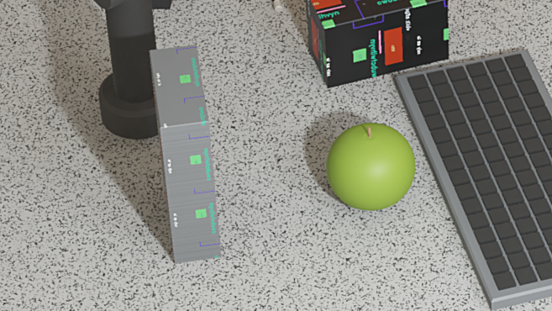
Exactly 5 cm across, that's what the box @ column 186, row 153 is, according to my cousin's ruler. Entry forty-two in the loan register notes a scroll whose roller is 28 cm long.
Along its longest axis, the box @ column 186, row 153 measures 22 cm.
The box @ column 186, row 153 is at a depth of 270 cm.
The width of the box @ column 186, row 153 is 5 cm.
